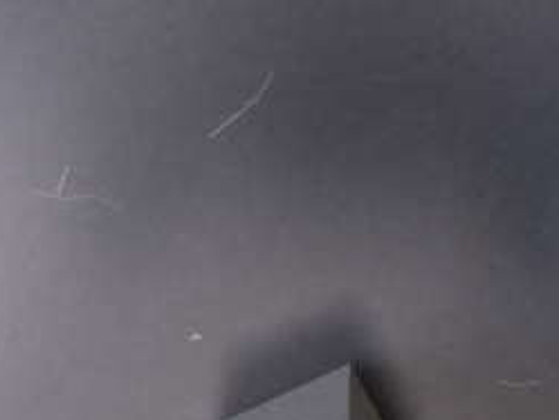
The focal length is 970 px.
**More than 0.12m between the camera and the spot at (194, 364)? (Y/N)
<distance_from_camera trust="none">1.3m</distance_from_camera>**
Y

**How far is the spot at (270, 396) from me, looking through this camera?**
In camera coordinates, the spot at (270, 396) has a depth of 0.152m.

